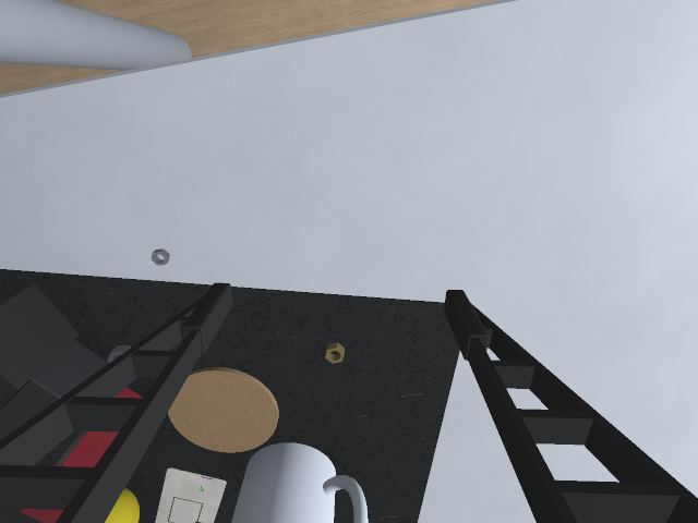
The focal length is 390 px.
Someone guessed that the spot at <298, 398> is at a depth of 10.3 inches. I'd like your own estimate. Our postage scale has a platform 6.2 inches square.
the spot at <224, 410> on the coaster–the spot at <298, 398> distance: 2.4 inches
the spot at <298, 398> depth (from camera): 12.2 inches
